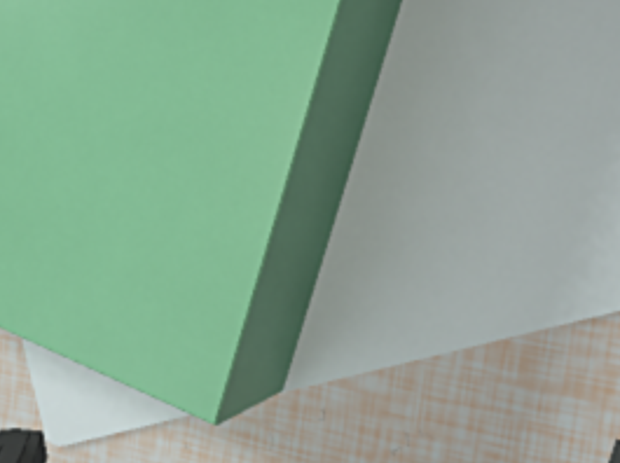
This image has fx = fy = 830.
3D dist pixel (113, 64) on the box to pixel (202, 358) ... 4 in.
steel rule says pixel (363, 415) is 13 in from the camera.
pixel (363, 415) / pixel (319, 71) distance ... 6 in.
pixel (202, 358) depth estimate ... 11 in.
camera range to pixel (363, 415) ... 13 in.
